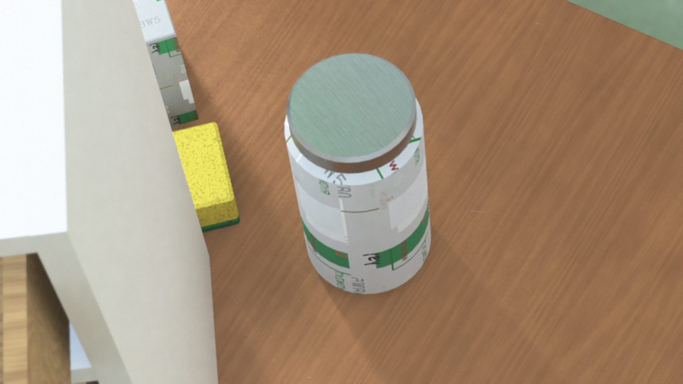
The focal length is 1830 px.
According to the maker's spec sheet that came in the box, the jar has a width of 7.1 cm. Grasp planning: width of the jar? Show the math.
True size = 7.1 cm, as given
Answer: 7.1 cm
